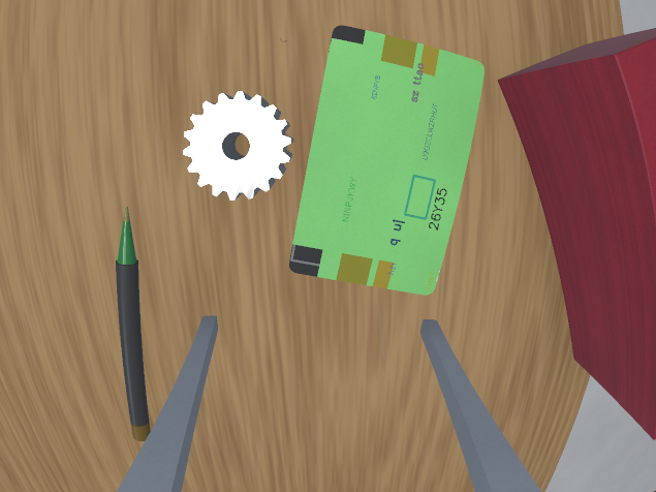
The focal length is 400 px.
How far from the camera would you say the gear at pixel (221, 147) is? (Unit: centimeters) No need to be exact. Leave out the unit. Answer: 11
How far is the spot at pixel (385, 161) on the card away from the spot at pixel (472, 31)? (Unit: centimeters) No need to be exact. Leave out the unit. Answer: 6
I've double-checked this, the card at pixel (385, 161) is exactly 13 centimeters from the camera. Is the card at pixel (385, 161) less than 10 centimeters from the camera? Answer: No.
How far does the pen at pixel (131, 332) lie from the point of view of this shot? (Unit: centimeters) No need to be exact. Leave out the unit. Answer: 13
